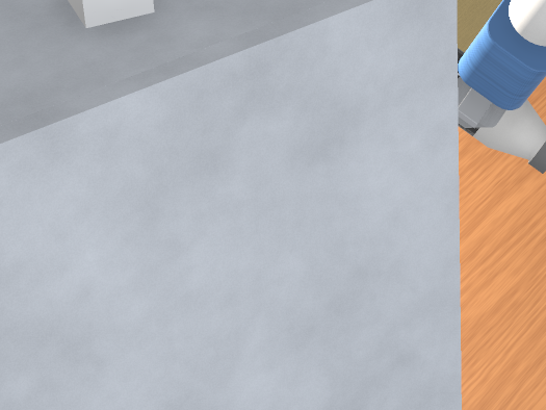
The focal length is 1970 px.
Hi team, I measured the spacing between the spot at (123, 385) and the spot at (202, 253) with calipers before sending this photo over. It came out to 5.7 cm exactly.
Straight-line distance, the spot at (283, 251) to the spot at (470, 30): 190.1 cm.
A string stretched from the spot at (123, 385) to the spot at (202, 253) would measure 5.7 cm.
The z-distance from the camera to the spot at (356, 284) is 77.2 cm.
